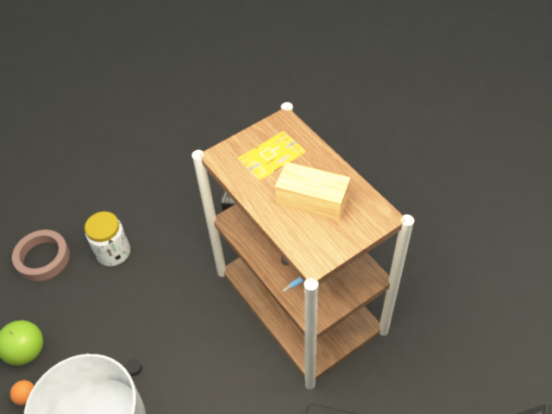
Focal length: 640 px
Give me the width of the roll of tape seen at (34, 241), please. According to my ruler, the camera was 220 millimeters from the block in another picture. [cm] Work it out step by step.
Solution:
Distance: about 123.9 cm
Endpoints: (16, 267), (65, 243)
Span in the image = sqrt((65 - 16)^2 + (267 - 243)^2) = 55 px
Physical span = distance * span in the image / focal length = 123.9 * 55 / 640 = 10.6 cm
